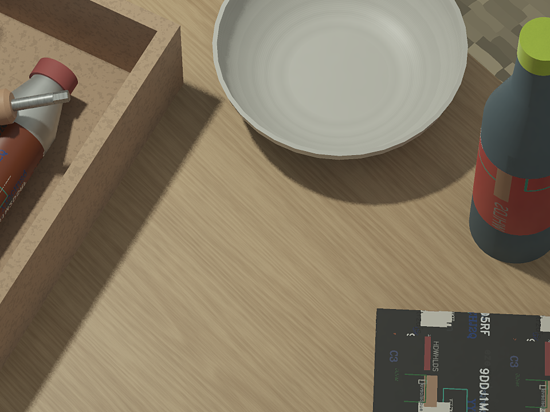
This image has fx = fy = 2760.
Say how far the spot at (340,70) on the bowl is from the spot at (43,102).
0.7 ft
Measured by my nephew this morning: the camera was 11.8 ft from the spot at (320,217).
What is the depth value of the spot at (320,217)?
11.8 ft
